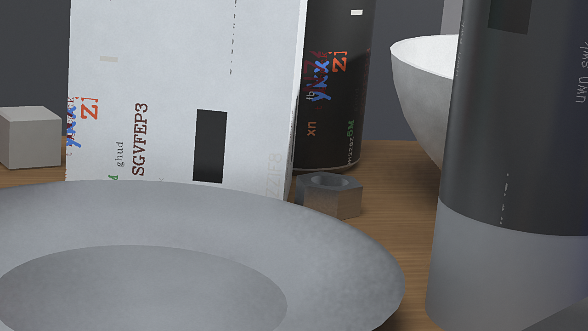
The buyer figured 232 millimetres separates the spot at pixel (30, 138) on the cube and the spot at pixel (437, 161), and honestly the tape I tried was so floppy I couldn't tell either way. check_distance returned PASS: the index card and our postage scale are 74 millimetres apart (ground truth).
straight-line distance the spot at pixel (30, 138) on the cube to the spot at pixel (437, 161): 182 millimetres
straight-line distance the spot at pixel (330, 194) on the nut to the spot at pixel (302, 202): 13 millimetres
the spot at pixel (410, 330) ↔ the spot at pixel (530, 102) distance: 84 millimetres
